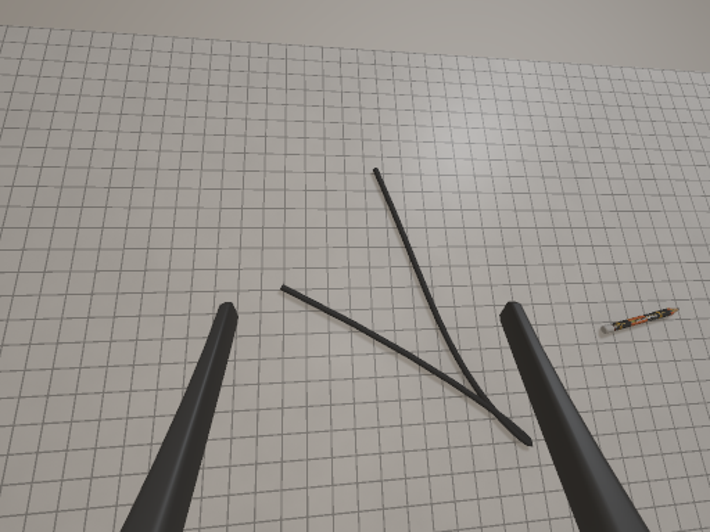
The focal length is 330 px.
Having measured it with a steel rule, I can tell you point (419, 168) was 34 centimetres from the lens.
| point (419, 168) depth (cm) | 34 |
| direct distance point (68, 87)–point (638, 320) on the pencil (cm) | 60 |
